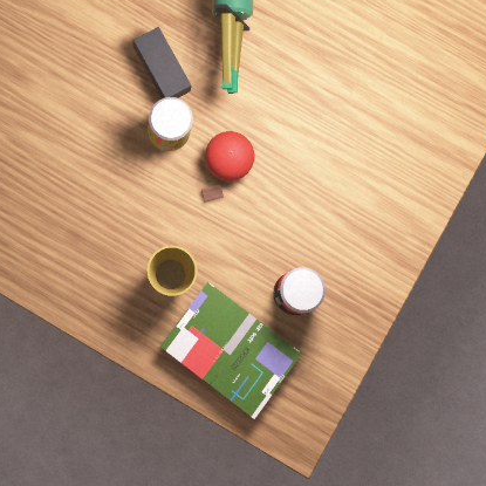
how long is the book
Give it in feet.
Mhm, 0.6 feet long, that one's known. 0.6 feet.
